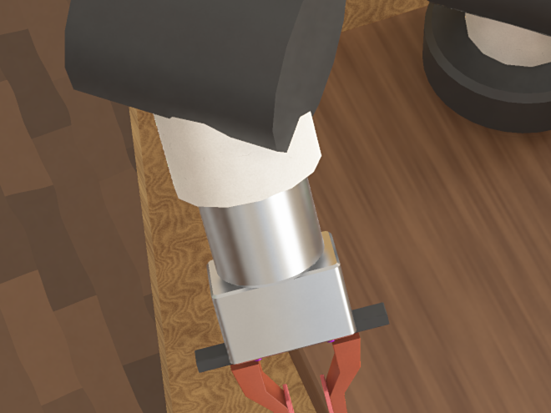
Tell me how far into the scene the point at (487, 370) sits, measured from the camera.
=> Roughly 42.6 in.
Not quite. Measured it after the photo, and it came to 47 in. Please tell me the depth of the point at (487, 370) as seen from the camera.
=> That's 47 in.
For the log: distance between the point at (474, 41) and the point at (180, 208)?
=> It comes to 13.5 in.
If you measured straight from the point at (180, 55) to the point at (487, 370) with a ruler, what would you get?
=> 14.3 in
